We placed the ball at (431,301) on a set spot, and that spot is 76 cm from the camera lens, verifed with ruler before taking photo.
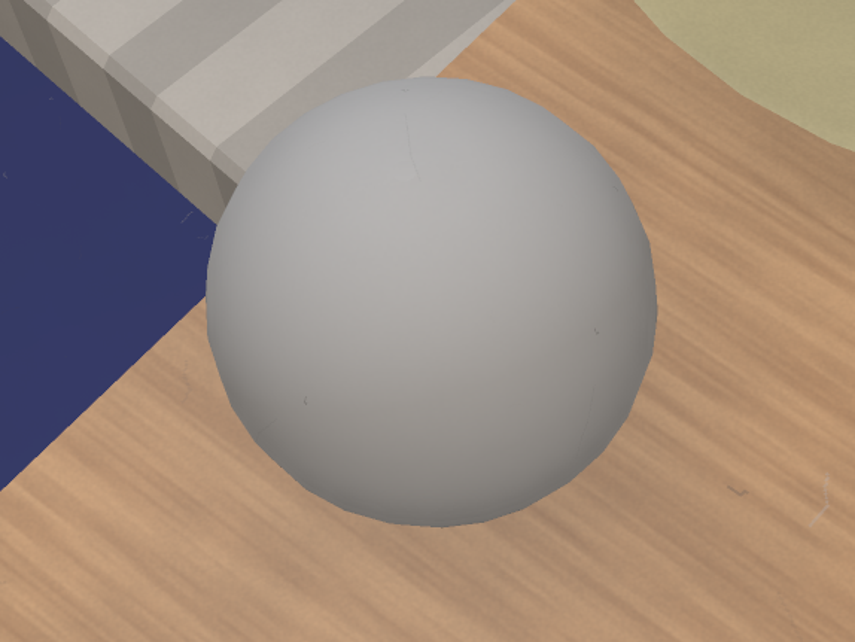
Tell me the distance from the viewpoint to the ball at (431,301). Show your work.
Depth ≈ 76.0 cm (as stated)
So the depth is 76.0 cm.
